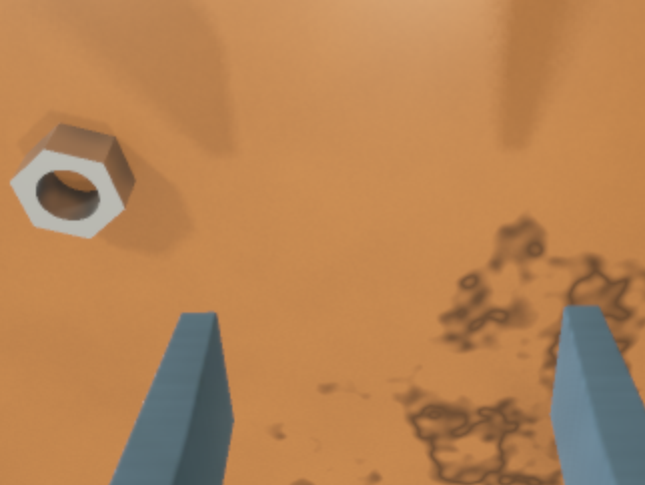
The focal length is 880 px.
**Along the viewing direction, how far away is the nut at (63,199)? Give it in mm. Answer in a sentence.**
Its depth is about 155 mm.

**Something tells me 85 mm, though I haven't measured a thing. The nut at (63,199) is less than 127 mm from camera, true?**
no

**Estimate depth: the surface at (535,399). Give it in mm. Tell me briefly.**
188 mm or so.

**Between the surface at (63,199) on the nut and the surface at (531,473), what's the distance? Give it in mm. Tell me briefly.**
Around 120 mm.

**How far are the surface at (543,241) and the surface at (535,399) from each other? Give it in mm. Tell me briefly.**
Around 43 mm, point to point.

